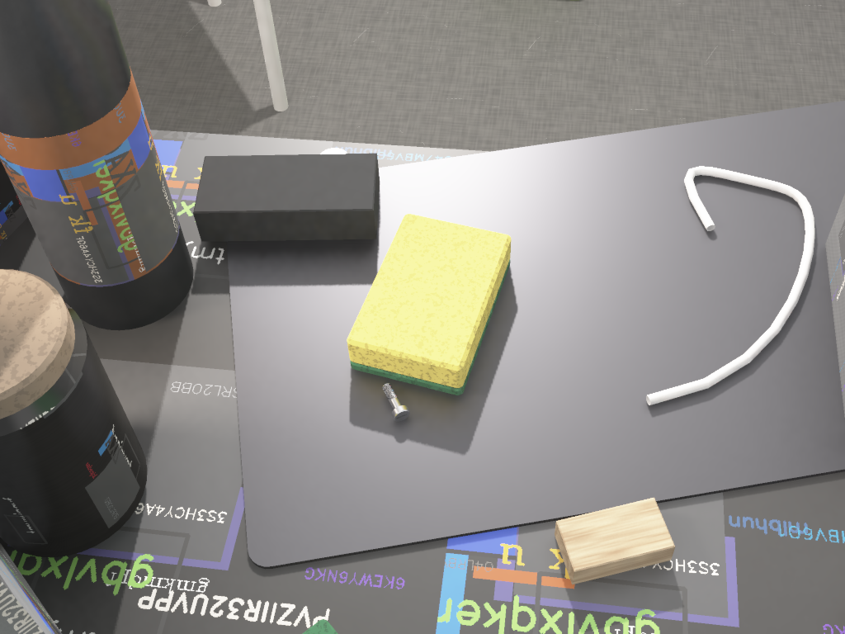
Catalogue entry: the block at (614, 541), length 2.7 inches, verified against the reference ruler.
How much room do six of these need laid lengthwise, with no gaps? That would be 16.2 inches.
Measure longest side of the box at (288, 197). 5.7 inches.
